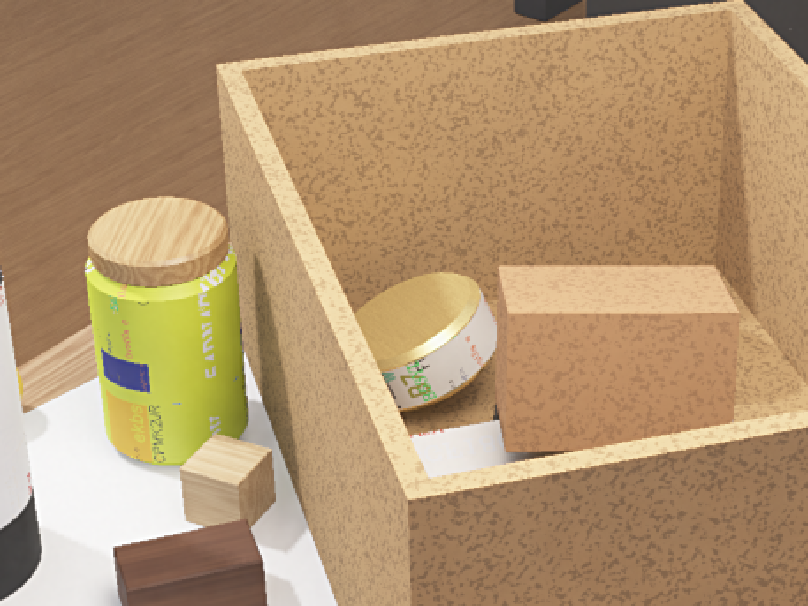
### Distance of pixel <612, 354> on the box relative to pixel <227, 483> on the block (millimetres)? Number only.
206

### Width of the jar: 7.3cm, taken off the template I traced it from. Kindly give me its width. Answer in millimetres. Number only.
73

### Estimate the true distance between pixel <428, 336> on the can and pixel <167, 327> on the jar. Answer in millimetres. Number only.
137

